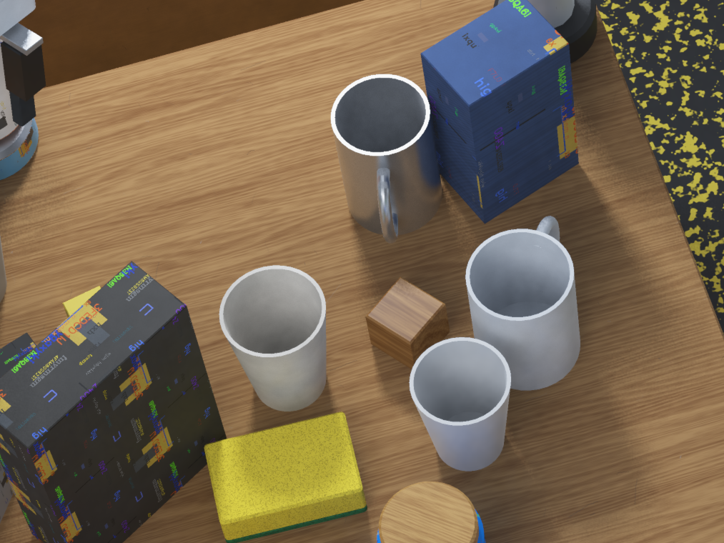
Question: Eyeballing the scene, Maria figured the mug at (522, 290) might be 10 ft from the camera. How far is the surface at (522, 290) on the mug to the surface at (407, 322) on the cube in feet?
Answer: About 0.3 ft.

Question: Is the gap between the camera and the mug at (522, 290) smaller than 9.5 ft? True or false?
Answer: true

